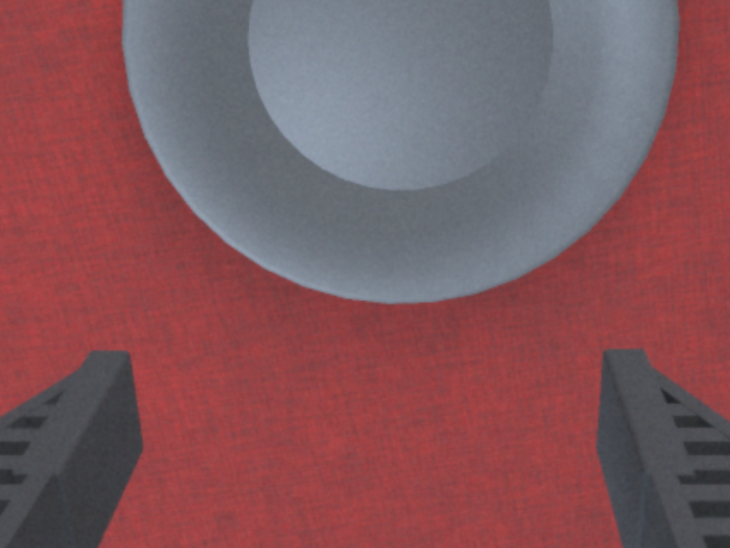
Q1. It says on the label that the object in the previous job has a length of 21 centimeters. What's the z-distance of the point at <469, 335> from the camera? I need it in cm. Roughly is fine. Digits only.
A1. 46

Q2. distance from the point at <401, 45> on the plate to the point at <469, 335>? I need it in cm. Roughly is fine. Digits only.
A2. 14

